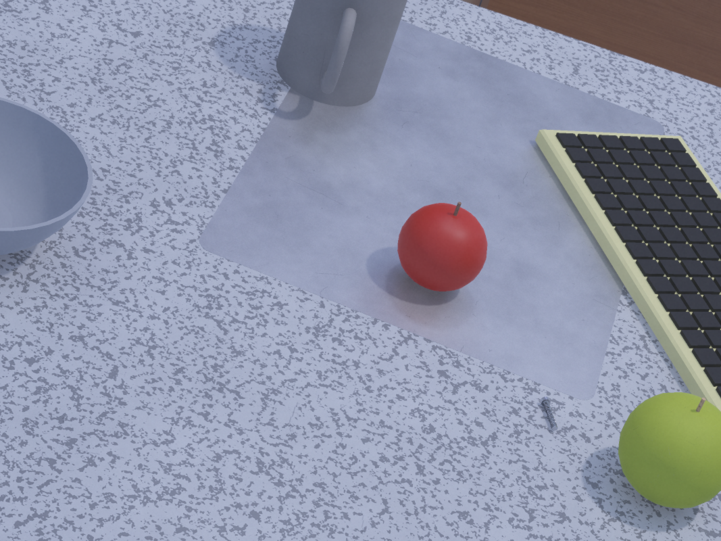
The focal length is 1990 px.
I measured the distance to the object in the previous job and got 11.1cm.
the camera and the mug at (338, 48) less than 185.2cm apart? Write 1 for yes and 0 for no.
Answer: 1
